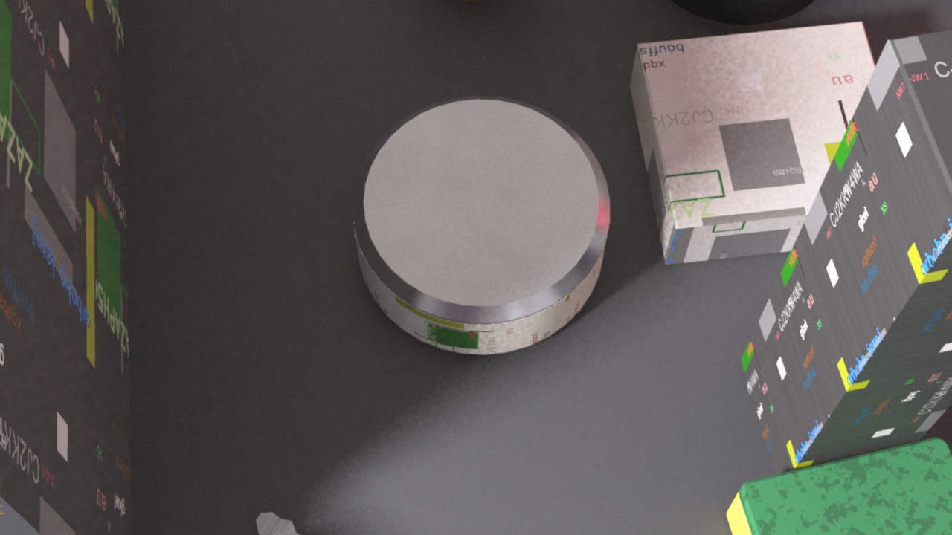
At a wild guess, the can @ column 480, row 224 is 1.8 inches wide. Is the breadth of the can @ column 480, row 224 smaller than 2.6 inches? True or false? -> false
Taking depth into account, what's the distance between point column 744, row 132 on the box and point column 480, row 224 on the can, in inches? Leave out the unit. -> 3.9
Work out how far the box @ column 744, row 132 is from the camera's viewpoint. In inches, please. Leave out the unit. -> 18.9
